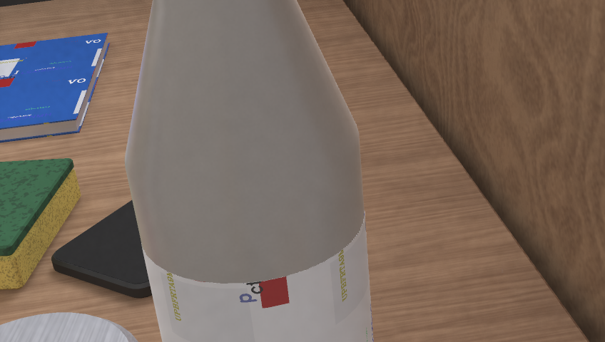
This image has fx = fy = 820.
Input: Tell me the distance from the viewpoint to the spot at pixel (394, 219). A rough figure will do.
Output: 0.44 m
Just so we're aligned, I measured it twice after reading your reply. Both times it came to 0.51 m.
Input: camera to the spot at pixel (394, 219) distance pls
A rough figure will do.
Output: 0.51 m
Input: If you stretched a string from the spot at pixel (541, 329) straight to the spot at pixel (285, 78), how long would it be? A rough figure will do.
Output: 0.25 m
